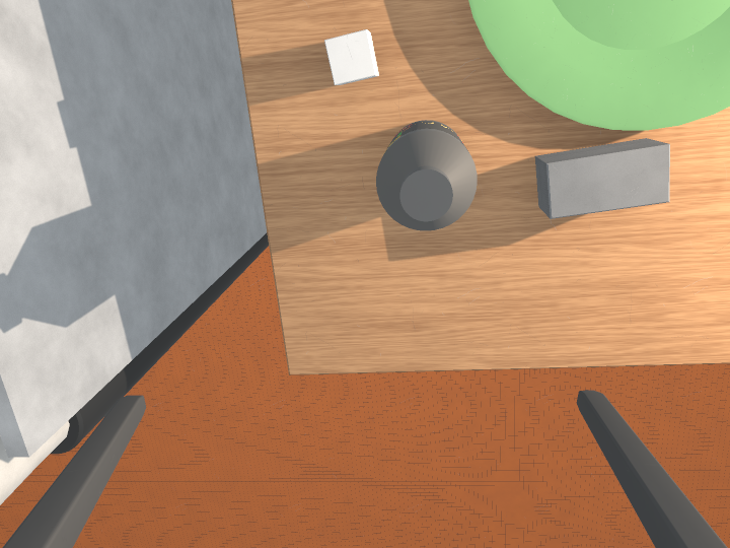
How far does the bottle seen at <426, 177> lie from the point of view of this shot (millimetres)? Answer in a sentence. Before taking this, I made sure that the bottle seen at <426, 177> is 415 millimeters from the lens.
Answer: The distance between the lens and the bottle seen at <426, 177> is 415 millimeters.
